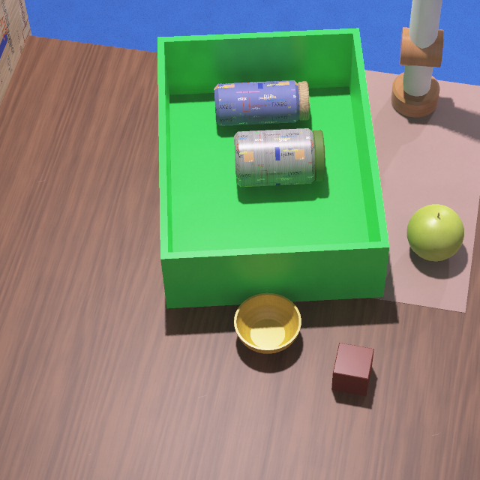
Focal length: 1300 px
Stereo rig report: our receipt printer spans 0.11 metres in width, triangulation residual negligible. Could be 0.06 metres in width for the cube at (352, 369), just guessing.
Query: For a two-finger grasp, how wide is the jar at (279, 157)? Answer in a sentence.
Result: I'd put it at 0.08 metres.
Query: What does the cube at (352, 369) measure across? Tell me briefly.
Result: roughly 0.05 metres
